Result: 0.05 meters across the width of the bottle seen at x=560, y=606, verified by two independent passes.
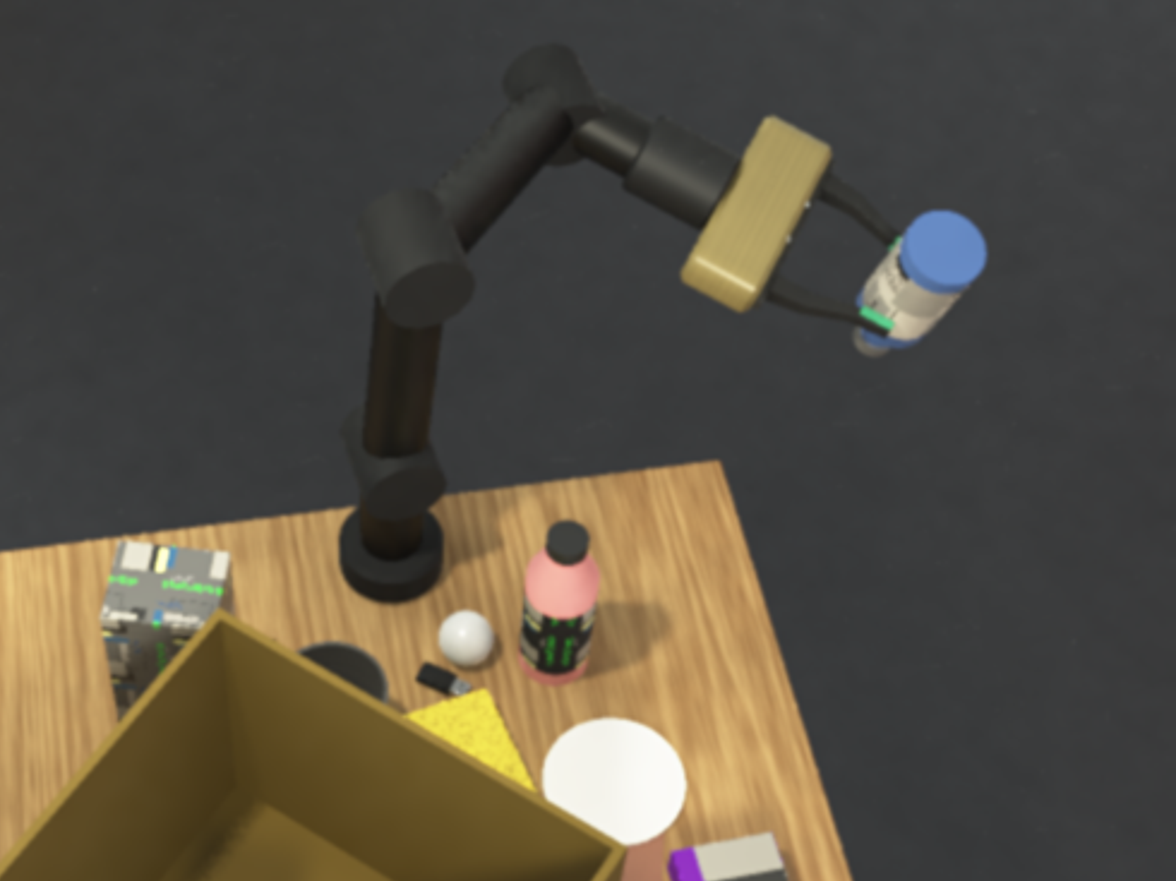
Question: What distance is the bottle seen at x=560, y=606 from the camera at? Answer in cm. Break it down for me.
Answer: Real size ≈ 5.0 cm (your figure)
Opposite edges: (523, 599), (592, 607)
Apparent size = √((592 − 523)² + (607 − 599)²) = 69 px
Focal length ≈ 2230 px
Distance = focal length × real size ÷ apparent size = 2230 × 5.0 ÷ 69 = 161.6 cm
